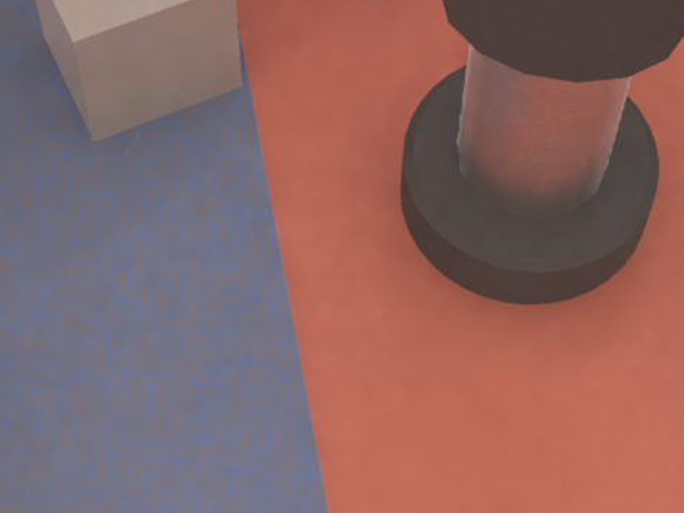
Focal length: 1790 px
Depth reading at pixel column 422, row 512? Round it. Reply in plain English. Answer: The distance between the lens and pixel column 422, row 512 is 0.65m.
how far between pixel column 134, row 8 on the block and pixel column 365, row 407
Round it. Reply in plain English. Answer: The Euclidean distance from pixel column 134, row 8 on the block to pixel column 365, row 407 measures 0.17m.
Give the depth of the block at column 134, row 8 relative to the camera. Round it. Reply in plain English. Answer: In camera coordinates, the block at column 134, row 8 has a depth of 0.67m.
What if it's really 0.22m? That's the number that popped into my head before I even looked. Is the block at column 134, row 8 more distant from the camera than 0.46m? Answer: Yes.
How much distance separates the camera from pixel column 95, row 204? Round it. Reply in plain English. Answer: The camera is separated from pixel column 95, row 204 by 0.71m.
